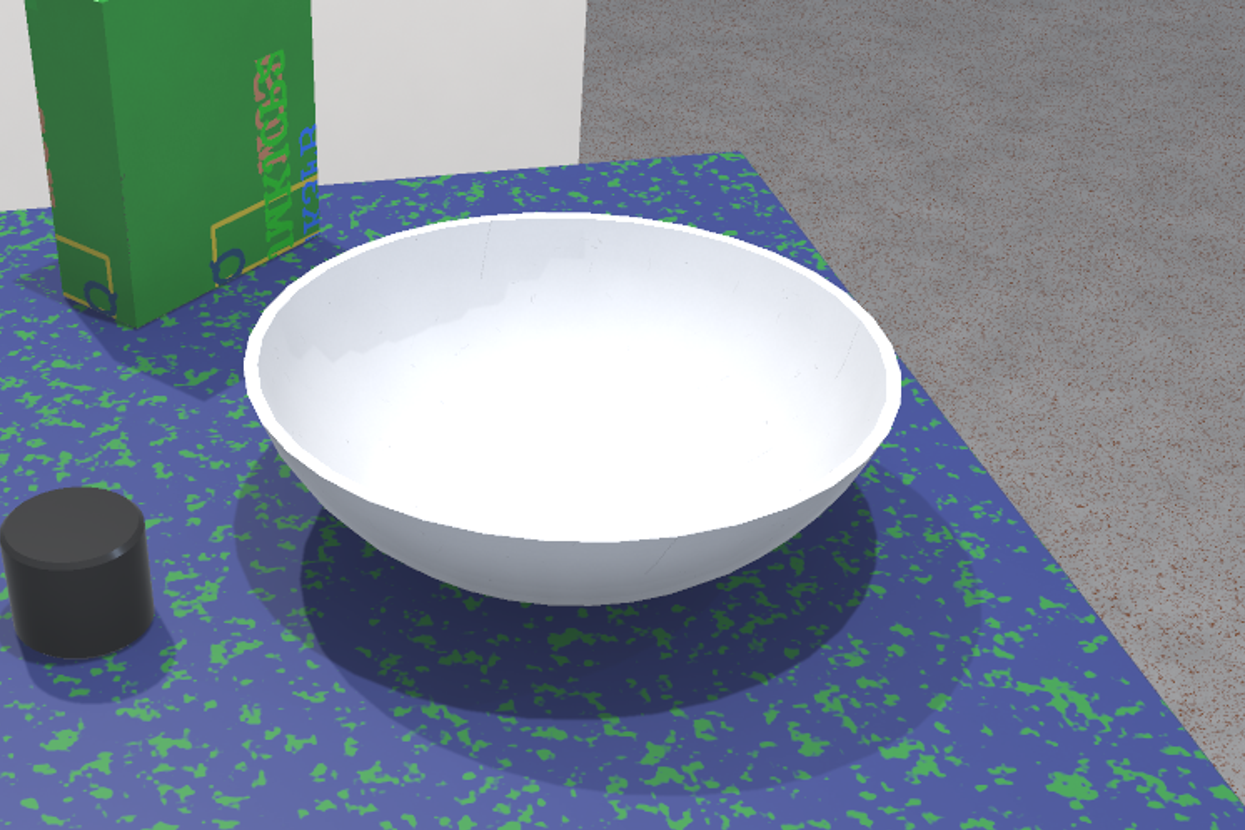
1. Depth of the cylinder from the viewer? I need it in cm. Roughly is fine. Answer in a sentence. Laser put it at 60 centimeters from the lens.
The camera sees the cylinder at a depth of 60 centimeters.
